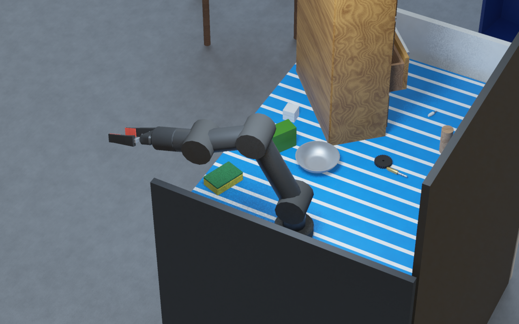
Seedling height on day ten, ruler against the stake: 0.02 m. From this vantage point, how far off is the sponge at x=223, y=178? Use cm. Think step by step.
Real span ~ 10.3 cm
Endpoints: (208, 187), (238, 168)
Span in pixels = sqrt((238 - 208)**2 + (187 - 168)**2) = 36 px
Focal length ~ 1320 px
Depth = focal length * real span / span in pixels = 1320 * 10.3 / 36 = 377.7 cm
